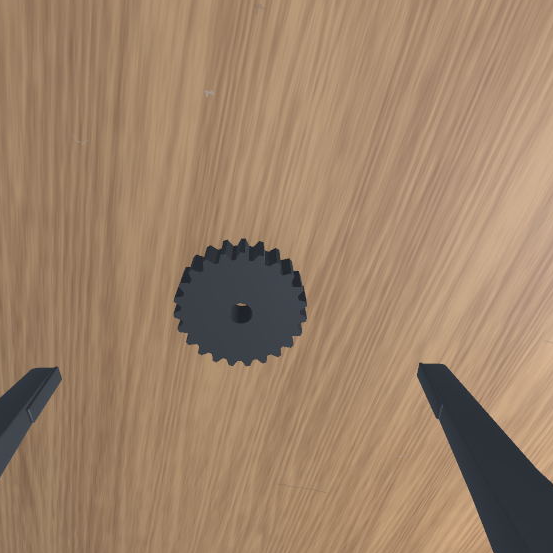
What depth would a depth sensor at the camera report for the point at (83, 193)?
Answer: 12.5 cm
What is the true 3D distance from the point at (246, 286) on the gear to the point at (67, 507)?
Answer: 15 cm
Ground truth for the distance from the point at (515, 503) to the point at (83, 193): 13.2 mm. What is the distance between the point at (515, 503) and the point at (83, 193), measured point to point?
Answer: It looks closer to 13.2 cm, so I'd double-check that 13.2 mm.
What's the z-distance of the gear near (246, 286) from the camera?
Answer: 12.9 cm
